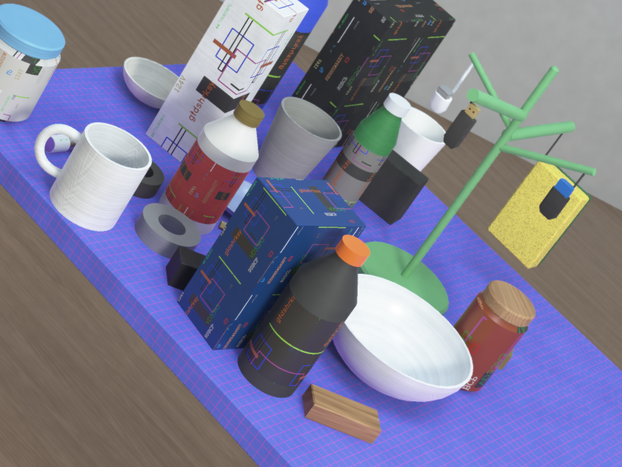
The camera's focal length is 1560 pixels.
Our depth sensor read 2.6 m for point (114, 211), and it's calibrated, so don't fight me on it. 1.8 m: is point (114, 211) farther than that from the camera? yep
